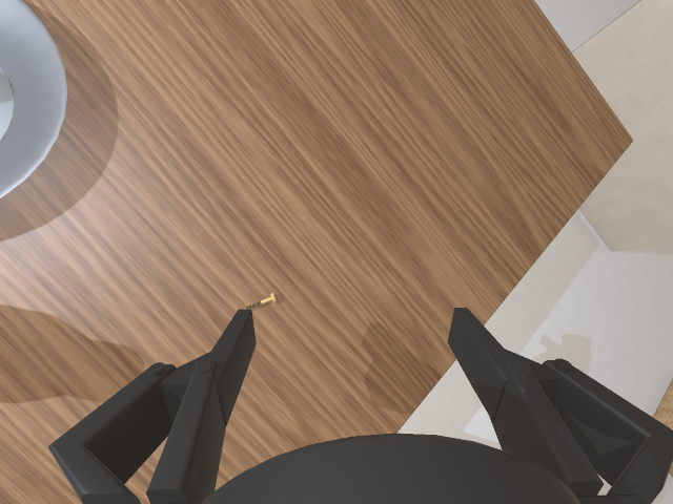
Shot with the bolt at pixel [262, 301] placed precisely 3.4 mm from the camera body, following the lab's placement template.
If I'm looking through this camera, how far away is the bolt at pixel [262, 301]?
3.4 mm can't be right. It looks like about 206 mm.
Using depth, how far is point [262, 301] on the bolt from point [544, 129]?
About 340 mm
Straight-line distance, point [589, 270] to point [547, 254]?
About 233 mm
